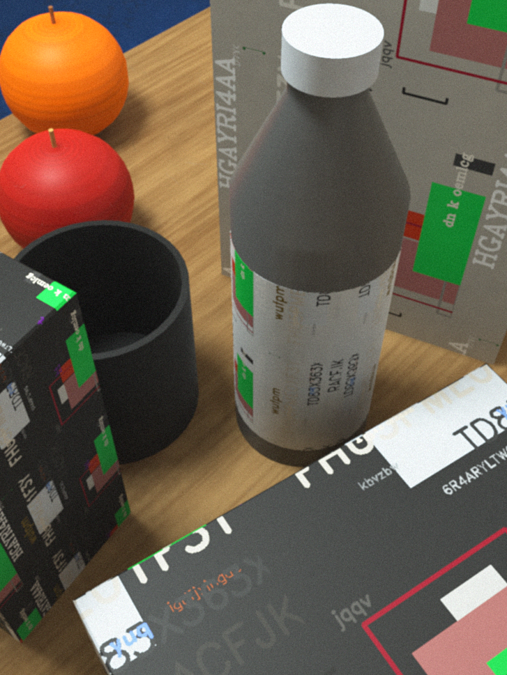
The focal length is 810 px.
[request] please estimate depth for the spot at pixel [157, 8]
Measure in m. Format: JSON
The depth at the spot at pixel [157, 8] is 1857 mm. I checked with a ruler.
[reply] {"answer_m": 1.857}
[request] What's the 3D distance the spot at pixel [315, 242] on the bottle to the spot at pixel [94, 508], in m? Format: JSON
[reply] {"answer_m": 0.143}
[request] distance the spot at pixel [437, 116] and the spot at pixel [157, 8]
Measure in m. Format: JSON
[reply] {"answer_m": 1.698}
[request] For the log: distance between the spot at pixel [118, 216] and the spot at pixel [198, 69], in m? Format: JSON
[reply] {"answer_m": 0.201}
